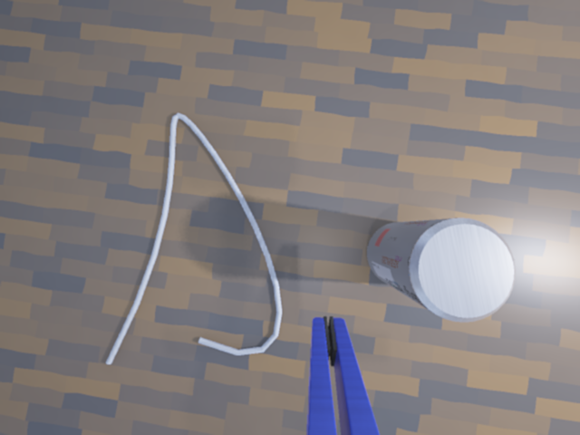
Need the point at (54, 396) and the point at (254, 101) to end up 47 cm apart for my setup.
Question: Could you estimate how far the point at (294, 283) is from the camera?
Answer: 29.8 cm

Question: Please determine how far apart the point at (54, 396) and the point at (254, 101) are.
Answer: 38.7 cm

